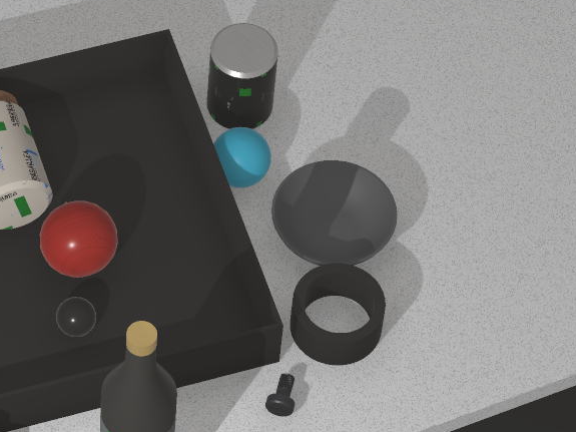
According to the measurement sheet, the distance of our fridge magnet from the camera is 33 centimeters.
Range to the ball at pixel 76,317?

approx. 362 centimeters

